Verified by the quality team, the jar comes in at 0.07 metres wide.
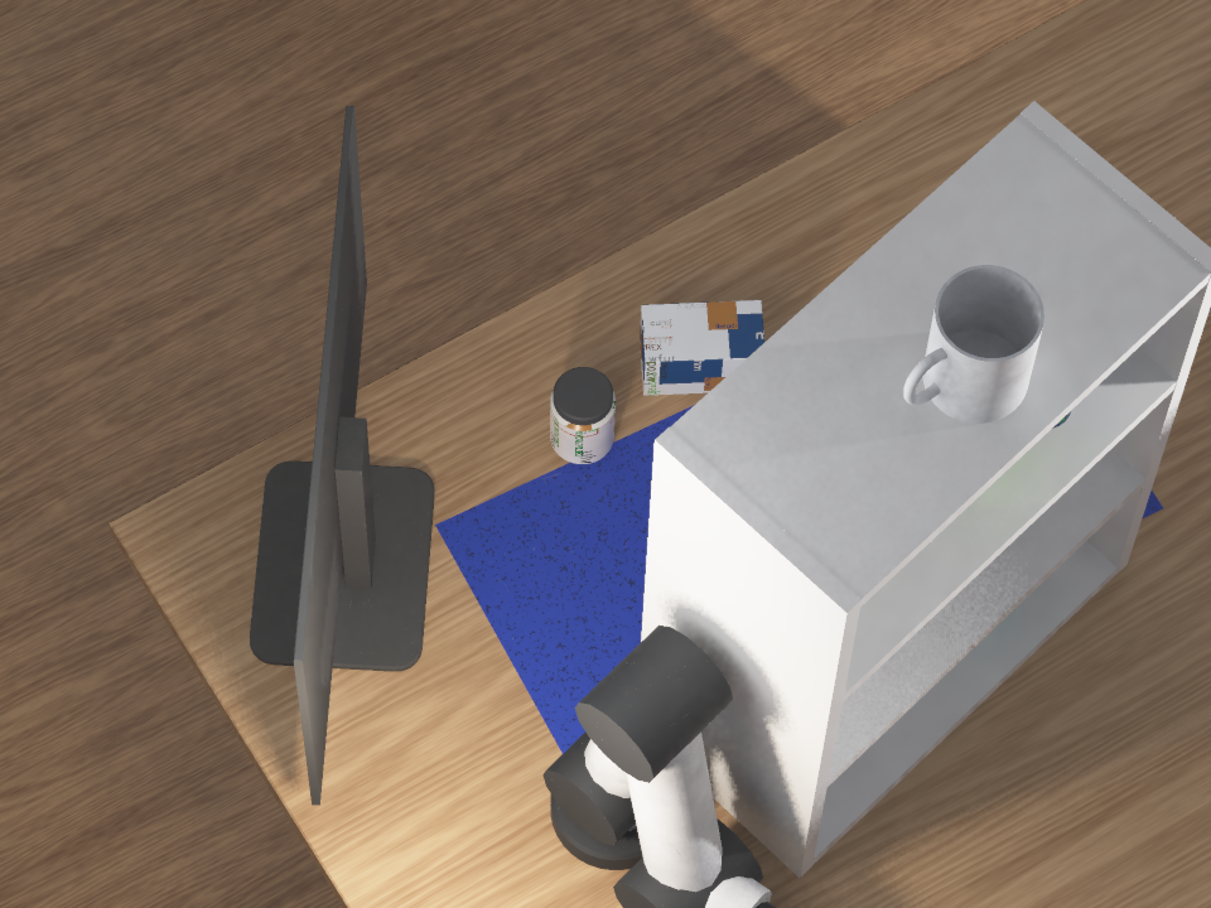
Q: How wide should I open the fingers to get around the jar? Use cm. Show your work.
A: Real span = 7.0 cm (your figure)
No estimate is needed, so the answer is 7.0 cm.
